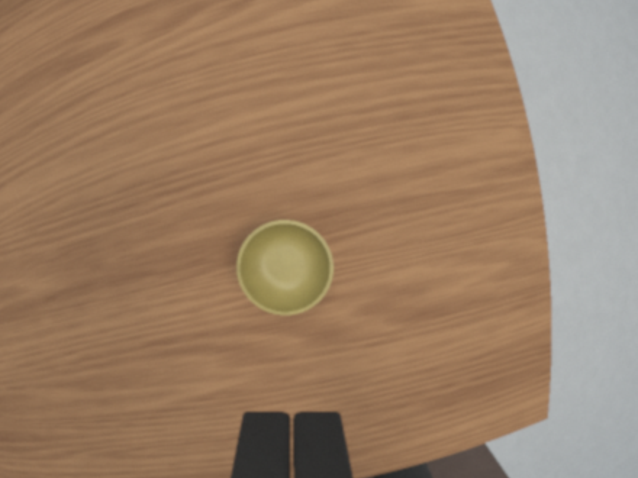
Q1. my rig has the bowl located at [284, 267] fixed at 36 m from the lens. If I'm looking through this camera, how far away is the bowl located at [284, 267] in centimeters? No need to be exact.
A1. It looks closer to 36 centimeters, so I'd double-check that 36 m.

